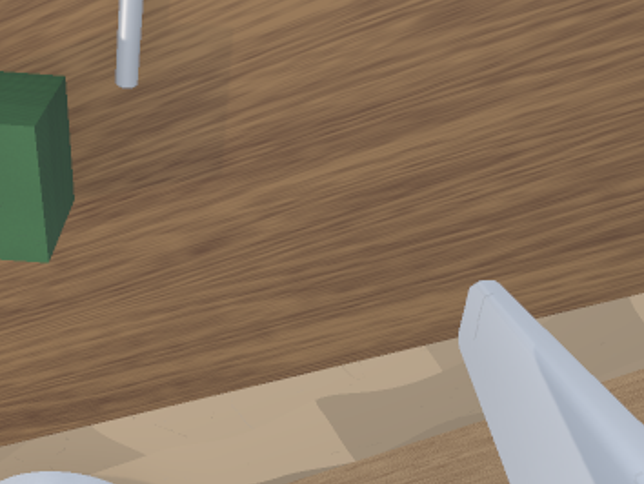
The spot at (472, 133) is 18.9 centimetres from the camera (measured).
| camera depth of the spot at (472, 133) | 18.9 centimetres |
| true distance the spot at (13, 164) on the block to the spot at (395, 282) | 13.6 centimetres |
